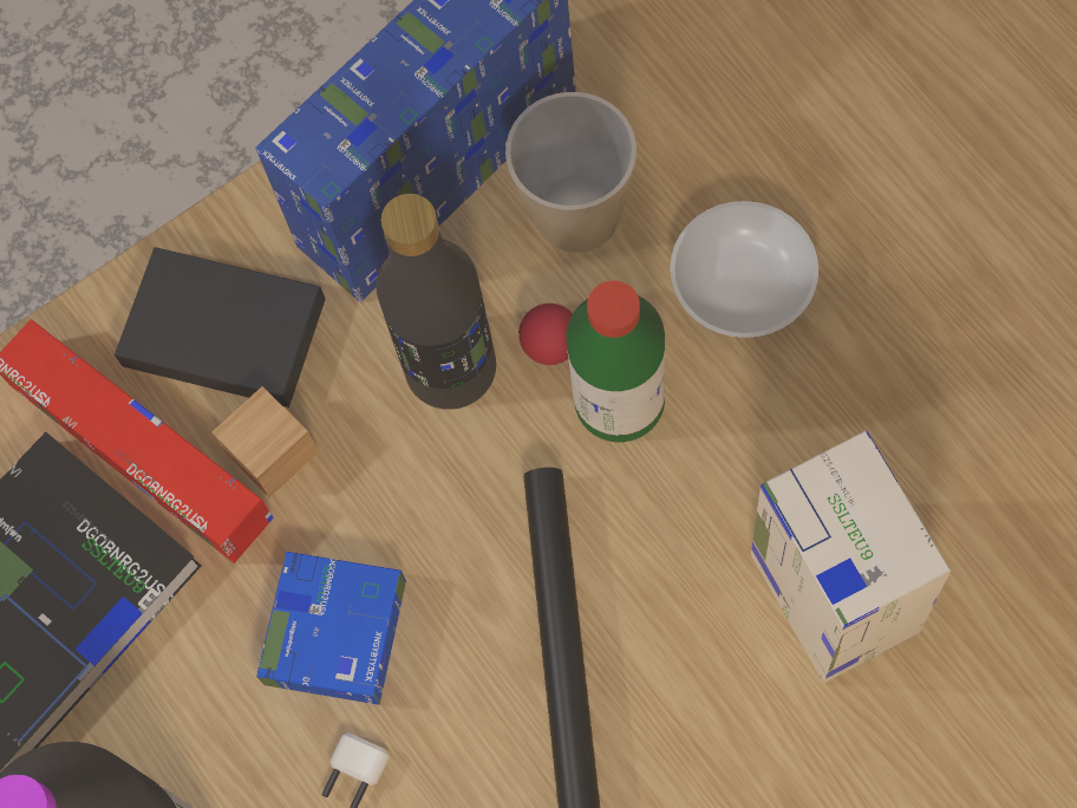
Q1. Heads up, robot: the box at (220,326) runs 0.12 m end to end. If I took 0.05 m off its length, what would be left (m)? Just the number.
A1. 0.07

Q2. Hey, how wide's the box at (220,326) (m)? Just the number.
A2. 0.08

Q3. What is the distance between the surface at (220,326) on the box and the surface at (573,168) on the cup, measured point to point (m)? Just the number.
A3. 0.26

